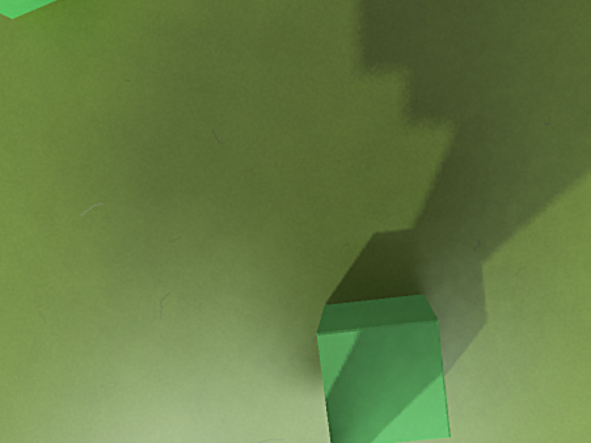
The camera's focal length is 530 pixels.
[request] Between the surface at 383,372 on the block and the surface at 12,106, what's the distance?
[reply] Roughly 11.9 centimetres.
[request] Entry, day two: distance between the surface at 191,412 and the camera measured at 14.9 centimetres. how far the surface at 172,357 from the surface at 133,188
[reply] Roughly 4.8 centimetres.
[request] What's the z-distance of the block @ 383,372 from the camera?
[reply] Roughly 11.4 centimetres.
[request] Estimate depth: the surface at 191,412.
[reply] 14.9 centimetres.
